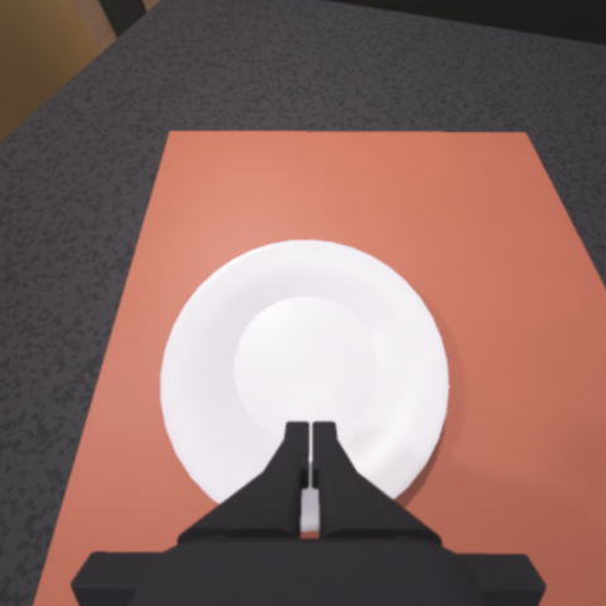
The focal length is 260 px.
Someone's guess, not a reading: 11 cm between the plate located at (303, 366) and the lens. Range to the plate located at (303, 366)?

14 cm

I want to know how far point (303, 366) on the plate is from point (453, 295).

10.4 cm

